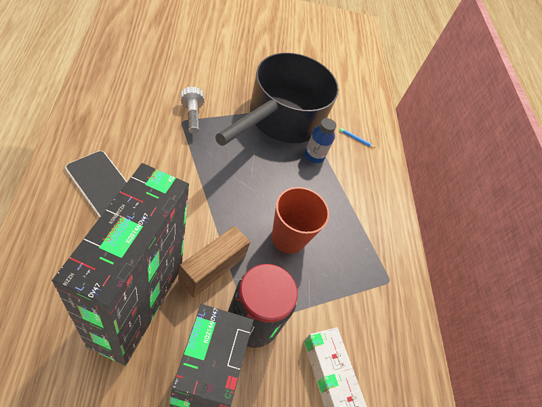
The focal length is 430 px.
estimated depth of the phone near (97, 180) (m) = 0.73
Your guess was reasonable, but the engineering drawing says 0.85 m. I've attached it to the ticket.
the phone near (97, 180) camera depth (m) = 0.85
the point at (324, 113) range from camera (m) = 0.98
